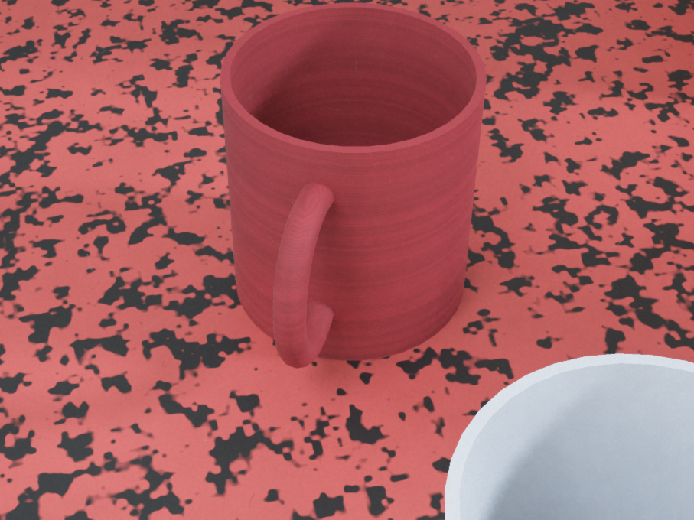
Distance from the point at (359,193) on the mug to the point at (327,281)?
3.9 centimeters.
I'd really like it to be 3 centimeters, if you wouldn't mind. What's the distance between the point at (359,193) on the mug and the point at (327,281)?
3.9 centimeters.
